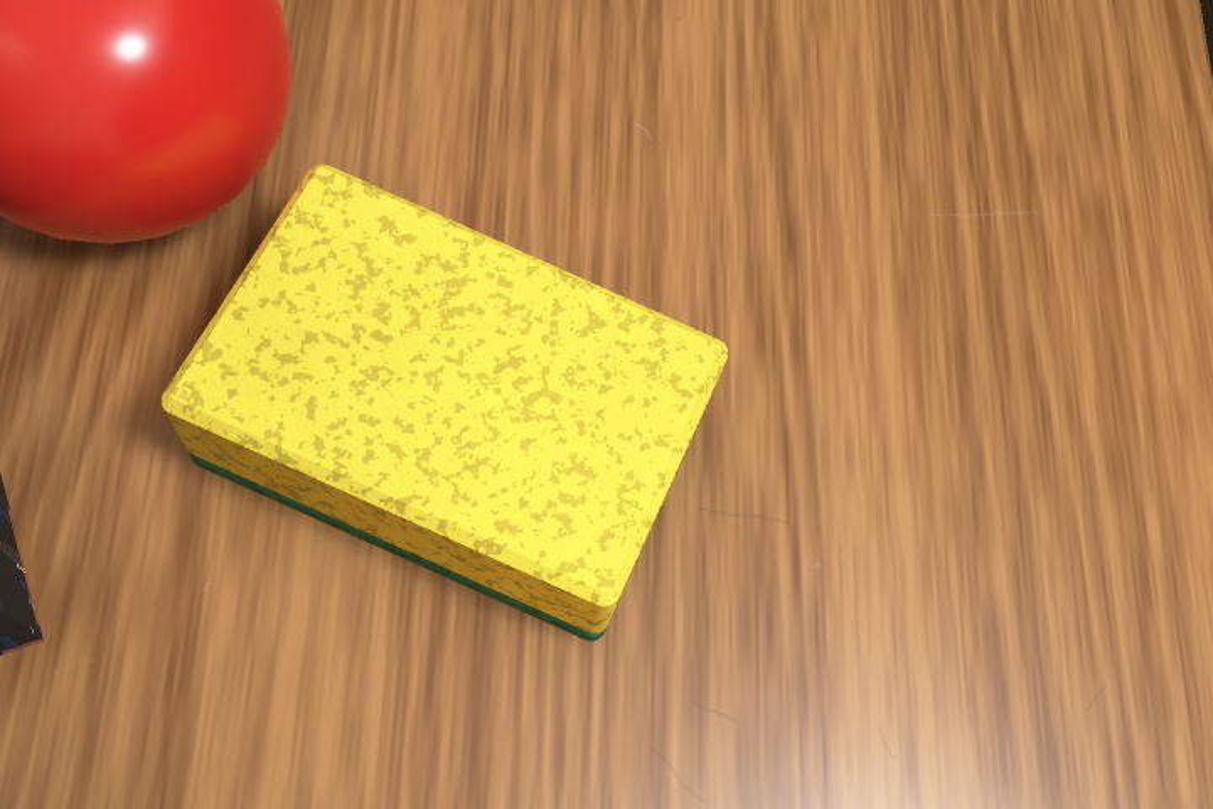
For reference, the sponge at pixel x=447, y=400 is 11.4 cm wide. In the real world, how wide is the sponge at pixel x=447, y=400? 11.4 cm
